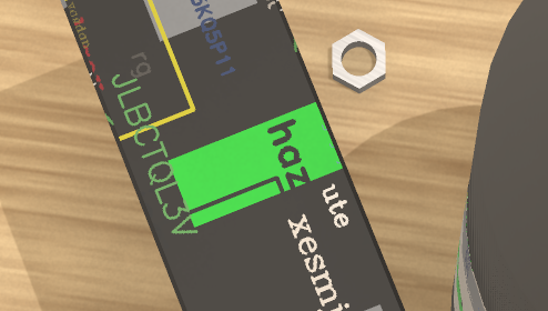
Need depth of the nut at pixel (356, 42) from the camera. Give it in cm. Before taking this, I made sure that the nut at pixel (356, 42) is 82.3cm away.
The camera is separated from the nut at pixel (356, 42) by 82.3 cm.
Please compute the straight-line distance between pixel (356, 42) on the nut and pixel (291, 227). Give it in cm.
Measured in 3D, the distance from pixel (356, 42) on the nut to pixel (291, 227) is 21.8 cm.
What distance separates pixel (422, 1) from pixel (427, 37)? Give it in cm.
Straight-line distance, pixel (422, 1) to pixel (427, 37): 1 cm.
